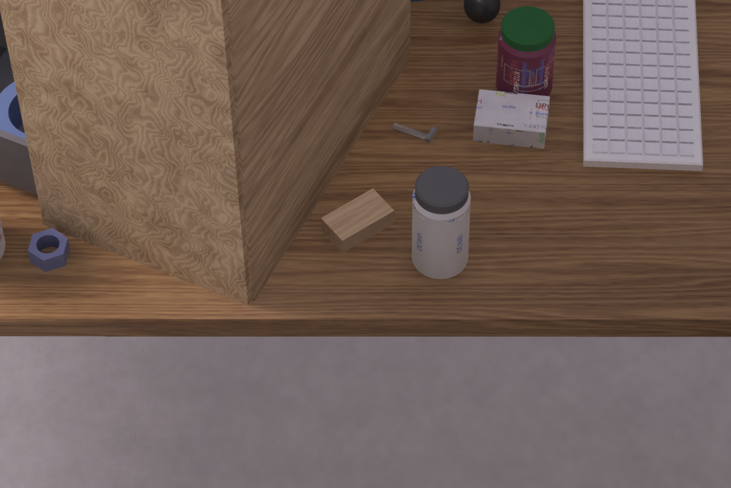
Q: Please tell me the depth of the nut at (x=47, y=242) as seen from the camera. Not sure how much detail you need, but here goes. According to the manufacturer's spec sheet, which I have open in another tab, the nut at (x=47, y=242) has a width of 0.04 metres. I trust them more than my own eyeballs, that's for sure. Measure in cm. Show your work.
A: Real size: about 4.0 cm (given)
Edges: (29, 256), (68, 243)
Size in pixels = sqrt((68 - 29)^2 + (256 - 243)^2) = 41 px
Focal length: about 2180 px
Depth = focal length * real size / size in pixels = 2180 * 4.0 / 41 = 212.7 cm
